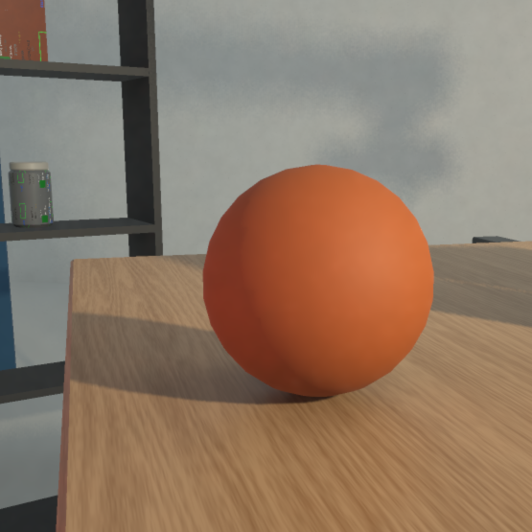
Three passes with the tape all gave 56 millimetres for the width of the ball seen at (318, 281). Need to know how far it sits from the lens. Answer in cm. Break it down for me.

Physical size ~ 5.6 cm, as given
Endpoints: (203, 280), (432, 280)
Size in the image = 432 - 203 = 229 px
Focal length ~ 740 px
Depth = focal length * physical size / size in the image = 740 * 5.6 / 229 = 18.1 cm
